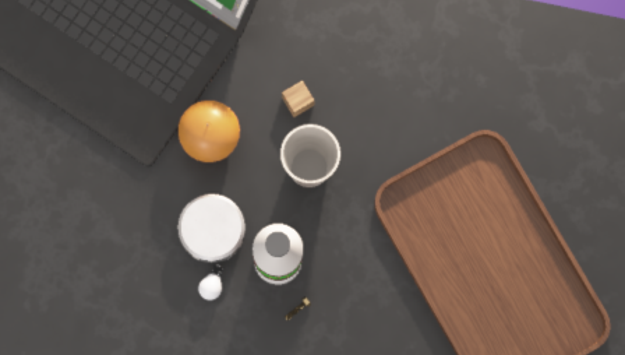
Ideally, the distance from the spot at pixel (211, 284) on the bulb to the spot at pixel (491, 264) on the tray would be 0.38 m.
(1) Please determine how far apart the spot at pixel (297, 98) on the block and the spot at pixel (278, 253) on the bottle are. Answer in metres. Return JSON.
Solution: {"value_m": 0.26}
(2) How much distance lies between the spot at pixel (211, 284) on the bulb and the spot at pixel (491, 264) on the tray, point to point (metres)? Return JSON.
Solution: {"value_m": 0.36}
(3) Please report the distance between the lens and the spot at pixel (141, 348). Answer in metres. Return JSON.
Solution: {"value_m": 2.17}
